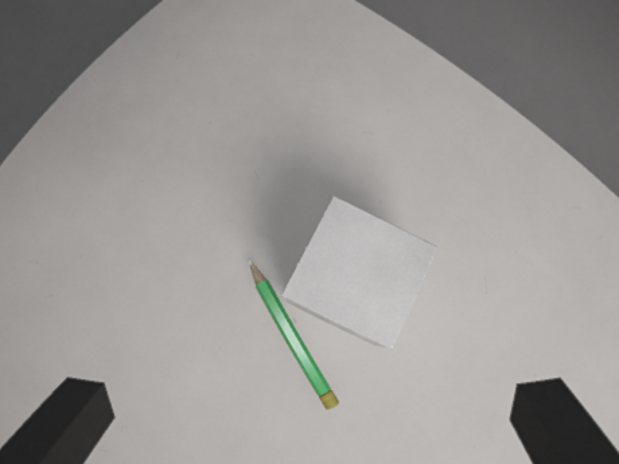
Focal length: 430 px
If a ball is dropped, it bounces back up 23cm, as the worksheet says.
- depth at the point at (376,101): 29cm
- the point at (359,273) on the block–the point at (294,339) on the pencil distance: 7cm
